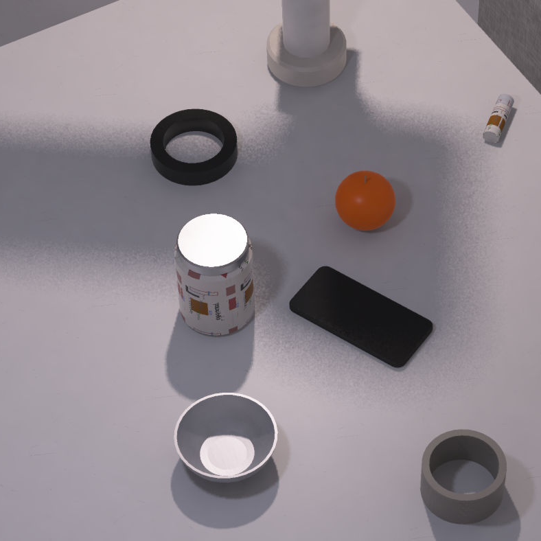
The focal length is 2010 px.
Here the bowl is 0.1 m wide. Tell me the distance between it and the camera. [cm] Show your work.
Actual size = 10.0 cm (your figure)
Edges: (174, 437), (277, 437)
Size in pixels = 277 - 174 = 103 px
Distance = focal length × actual size / size in pixels = 2010 × 10.0 / 103 = 195.1 cm
